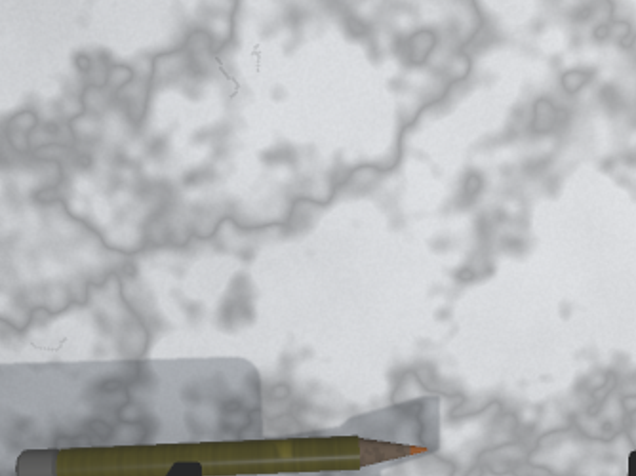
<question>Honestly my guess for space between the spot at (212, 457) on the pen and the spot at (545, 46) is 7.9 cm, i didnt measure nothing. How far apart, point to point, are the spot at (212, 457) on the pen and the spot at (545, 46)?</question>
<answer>About 11 cm</answer>
